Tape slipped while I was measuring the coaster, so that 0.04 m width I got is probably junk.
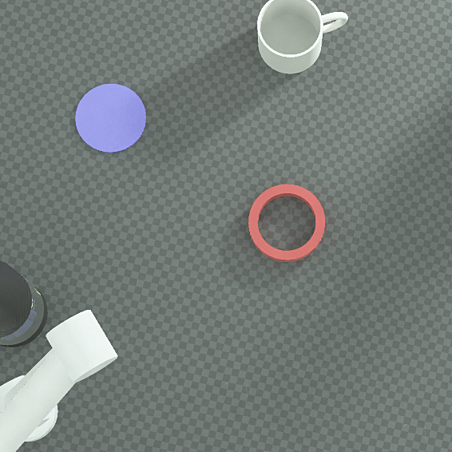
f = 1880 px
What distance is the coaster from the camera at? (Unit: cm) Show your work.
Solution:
Physical size ~ 9.1 cm
Edges: (76, 118), (145, 118)
Size in pixels = 145 - 76 = 69 px
Depth = focal length * physical size / size in pixels = 1880 * 9.1 / 69 = 247.9 cm
